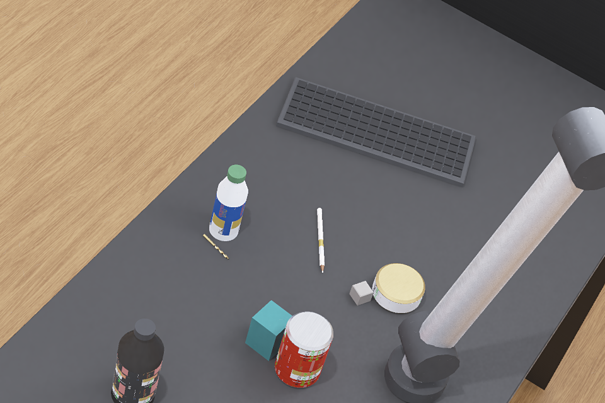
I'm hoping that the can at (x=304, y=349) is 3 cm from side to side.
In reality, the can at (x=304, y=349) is 7 cm wide.
